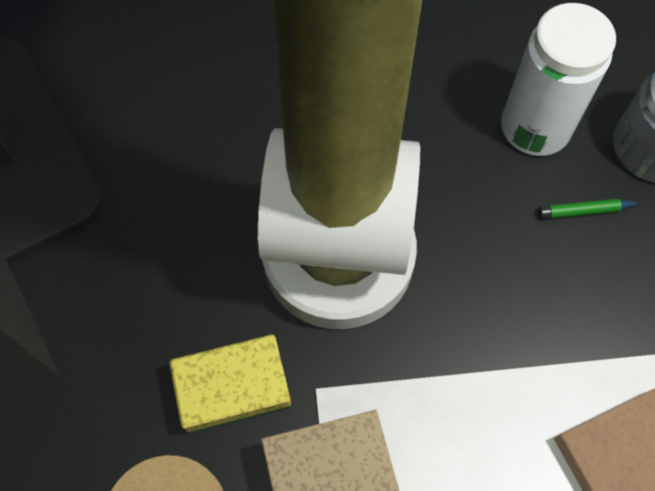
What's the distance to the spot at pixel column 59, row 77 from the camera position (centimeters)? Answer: I'd estimate 78.8 cm.
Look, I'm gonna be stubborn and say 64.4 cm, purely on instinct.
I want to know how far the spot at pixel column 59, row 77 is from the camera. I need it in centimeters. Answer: Roughly 78.8 cm from the viewpoint.
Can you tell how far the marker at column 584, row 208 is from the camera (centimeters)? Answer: The depth is 72.1 cm.
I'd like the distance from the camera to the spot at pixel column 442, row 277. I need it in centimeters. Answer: The camera is 70.8 cm from the spot at pixel column 442, row 277.
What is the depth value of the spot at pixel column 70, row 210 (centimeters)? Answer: It's 72.2 cm away.
